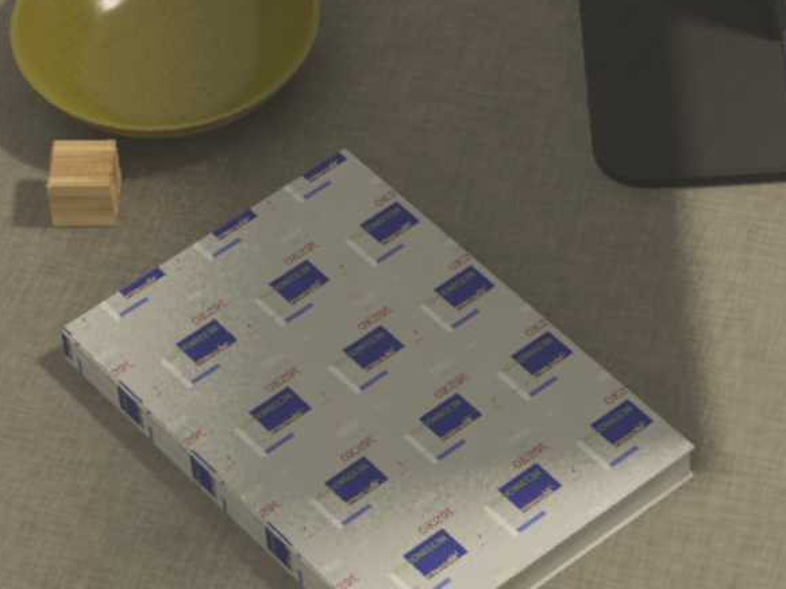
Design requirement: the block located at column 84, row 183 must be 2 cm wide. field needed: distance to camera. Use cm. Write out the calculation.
Actual span ≈ 3.3 cm
Endpoints: (47, 183), (120, 183)
Span in pixels = 120 - 47 = 73 px
Focal length ≈ 3980 px
Depth = focal length · actual span / span in pixels = 3980 · 3.3 / 73 = 179.9 cm
